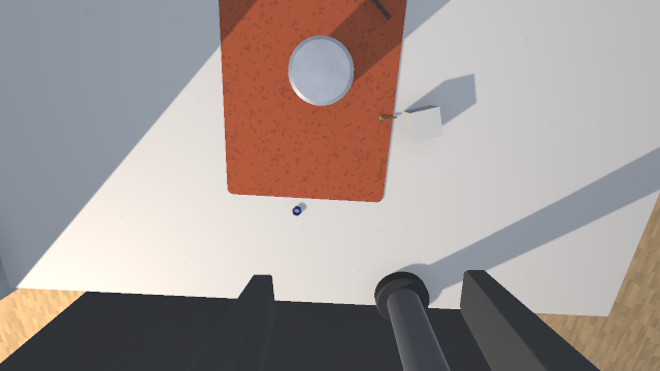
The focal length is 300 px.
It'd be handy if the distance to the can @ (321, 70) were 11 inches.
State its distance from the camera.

approx. 11.8 inches

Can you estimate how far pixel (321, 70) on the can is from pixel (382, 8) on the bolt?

approx. 6.1 inches

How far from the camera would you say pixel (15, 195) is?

approx. 18.5 inches

